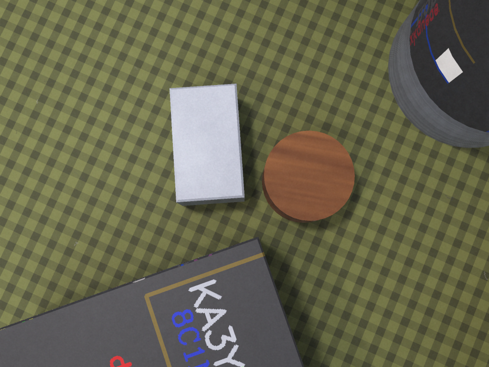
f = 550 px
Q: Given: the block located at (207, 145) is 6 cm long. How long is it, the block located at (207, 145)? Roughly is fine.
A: 6 cm
